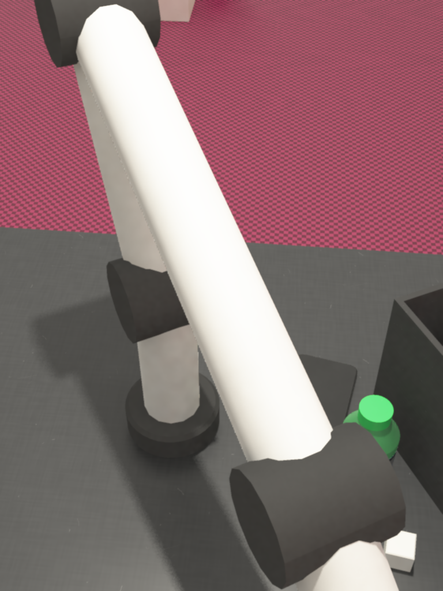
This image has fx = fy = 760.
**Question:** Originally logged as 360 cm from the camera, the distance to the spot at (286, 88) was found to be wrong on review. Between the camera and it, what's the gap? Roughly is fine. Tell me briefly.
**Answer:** It's about 299 cm away.

